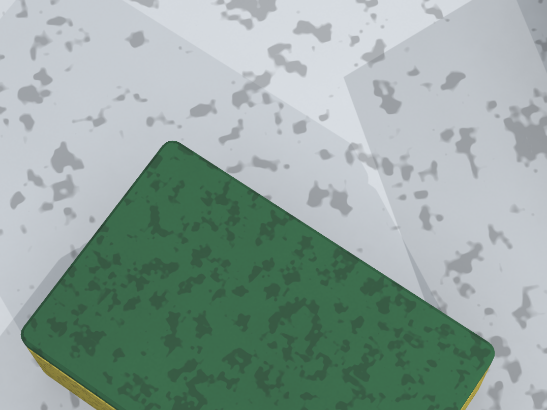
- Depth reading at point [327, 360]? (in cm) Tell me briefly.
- 41 centimeters, roughly.
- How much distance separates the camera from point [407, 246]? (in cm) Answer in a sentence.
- I'd say 46 centimeters.
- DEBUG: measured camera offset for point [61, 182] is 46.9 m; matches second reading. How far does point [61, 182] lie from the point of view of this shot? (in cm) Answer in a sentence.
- About 46.9 centimeters, going by the photo. Is 46.9 m a typo?
